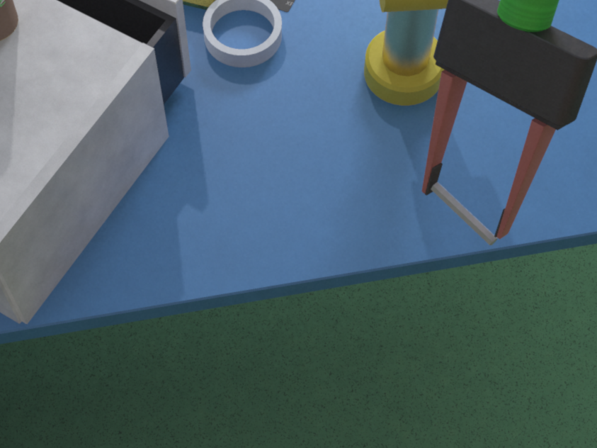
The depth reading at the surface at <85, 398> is 2.186 m.
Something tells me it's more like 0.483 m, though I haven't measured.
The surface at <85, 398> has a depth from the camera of 2.186 m.
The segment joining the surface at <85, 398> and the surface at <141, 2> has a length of 1.097 m.
